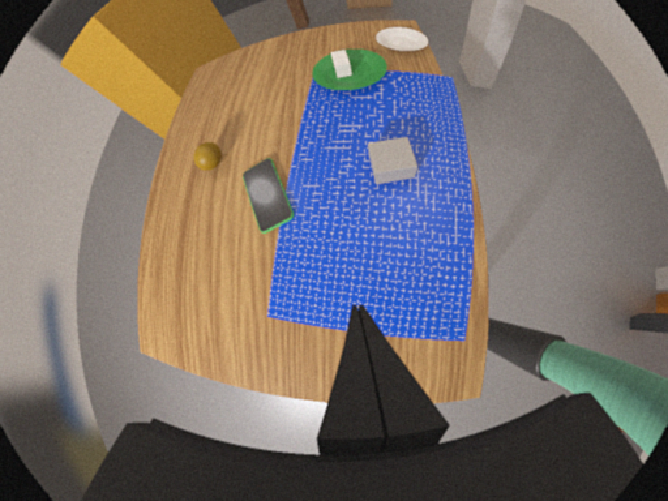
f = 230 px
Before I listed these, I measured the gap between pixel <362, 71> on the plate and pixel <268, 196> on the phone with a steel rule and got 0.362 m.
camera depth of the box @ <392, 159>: 0.336 m.
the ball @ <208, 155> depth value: 0.403 m.
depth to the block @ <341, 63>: 0.393 m.
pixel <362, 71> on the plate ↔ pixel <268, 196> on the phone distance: 0.362 m.
